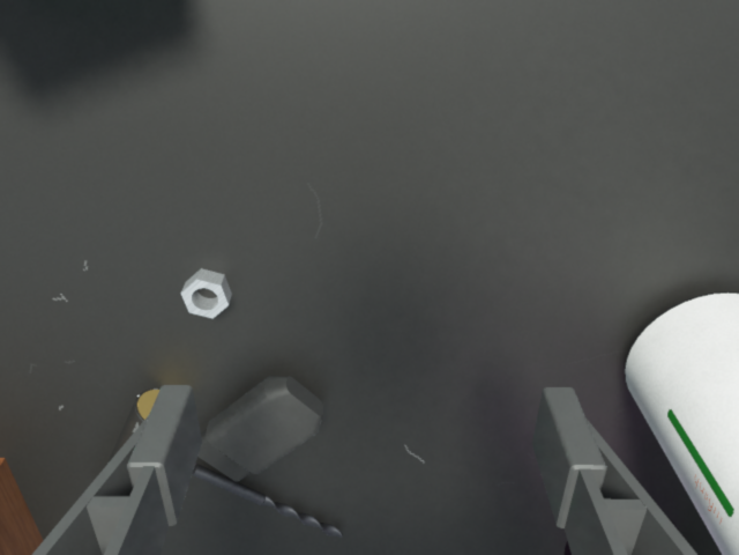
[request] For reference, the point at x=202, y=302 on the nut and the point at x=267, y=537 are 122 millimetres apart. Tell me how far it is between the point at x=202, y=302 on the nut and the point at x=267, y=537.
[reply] 122 millimetres.
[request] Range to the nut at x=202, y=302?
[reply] 198 millimetres.
